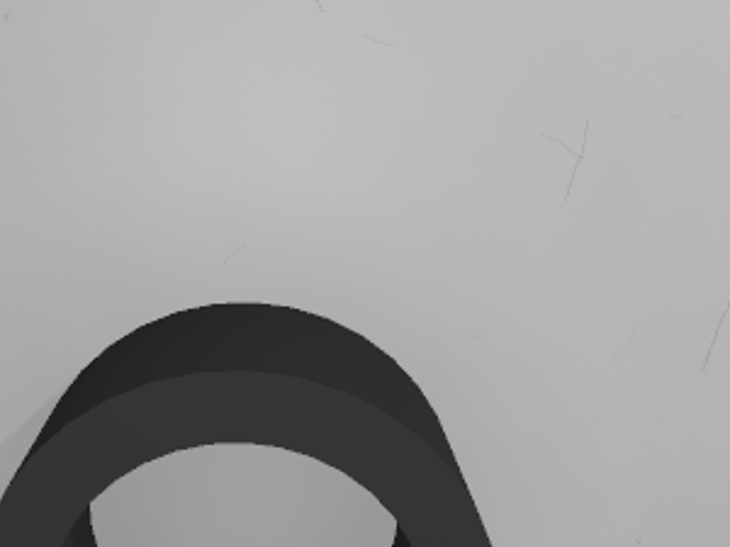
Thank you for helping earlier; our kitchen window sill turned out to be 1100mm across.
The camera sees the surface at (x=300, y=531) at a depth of 244mm.
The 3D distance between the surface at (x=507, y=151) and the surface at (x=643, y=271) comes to 43mm.
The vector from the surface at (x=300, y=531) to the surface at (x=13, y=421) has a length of 75mm.
